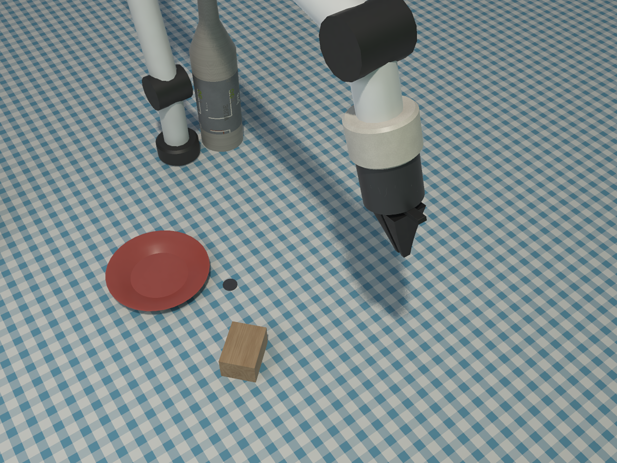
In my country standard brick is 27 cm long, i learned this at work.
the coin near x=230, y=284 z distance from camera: 96.6 cm.
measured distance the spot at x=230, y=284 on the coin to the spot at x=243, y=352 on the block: 14.4 cm.
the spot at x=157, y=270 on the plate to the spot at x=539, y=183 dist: 65.6 cm.
